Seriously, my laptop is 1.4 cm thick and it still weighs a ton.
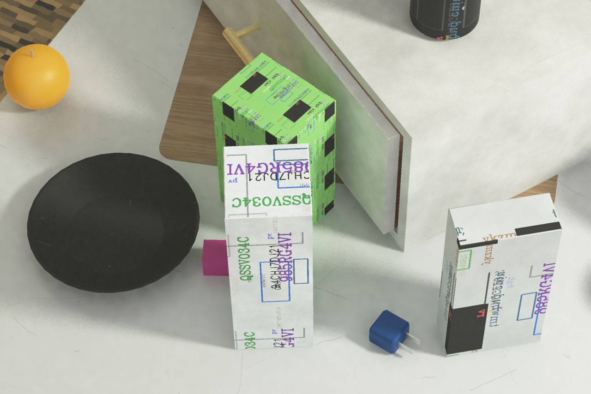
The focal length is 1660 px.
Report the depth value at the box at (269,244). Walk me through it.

Physical size ≈ 7.3 cm
Opposite edges: (226, 248), (312, 244)
Apparent size = √((312 - 226)² + (248 - 244)²) = 86 px
Distance from the camera = focal length · physical size / apparent size = 1660 · 7.3 / 86 = 140.9 cm
